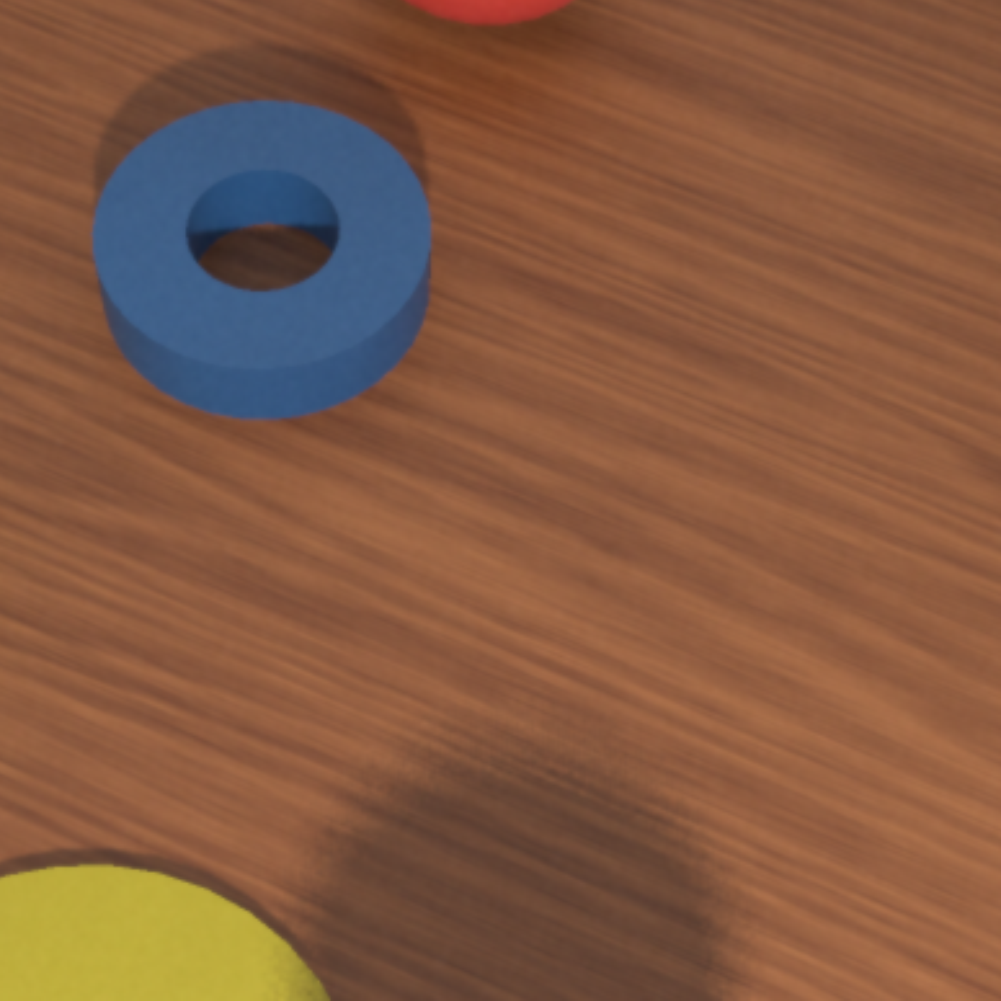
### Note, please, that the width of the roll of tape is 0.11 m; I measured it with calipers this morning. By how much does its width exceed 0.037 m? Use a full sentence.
That would be 0.073 m.

